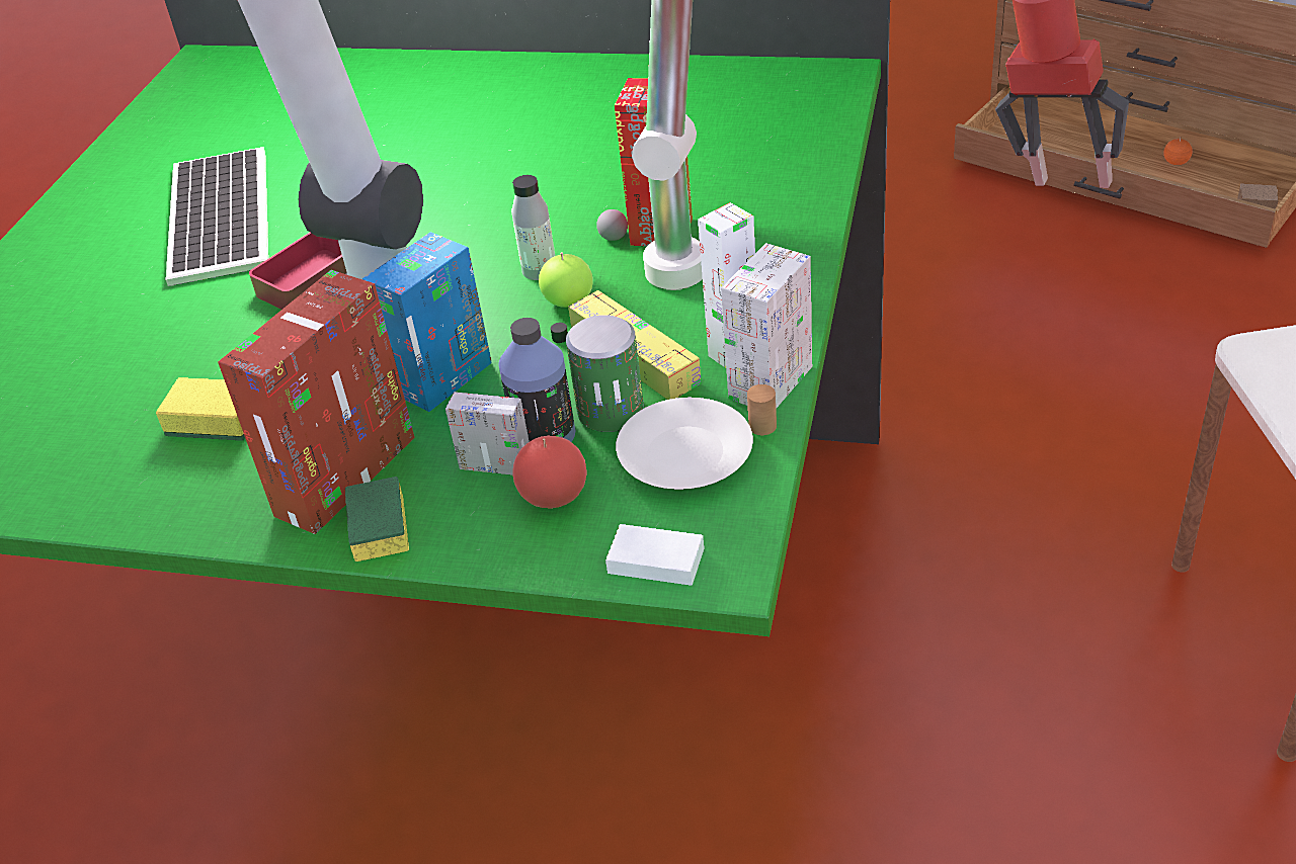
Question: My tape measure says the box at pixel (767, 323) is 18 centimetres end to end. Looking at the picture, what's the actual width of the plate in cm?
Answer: 17 centimetres

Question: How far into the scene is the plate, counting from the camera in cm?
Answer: 186 centimetres

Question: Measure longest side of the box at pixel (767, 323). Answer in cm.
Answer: 18 centimetres

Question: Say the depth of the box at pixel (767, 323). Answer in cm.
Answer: 179 centimetres

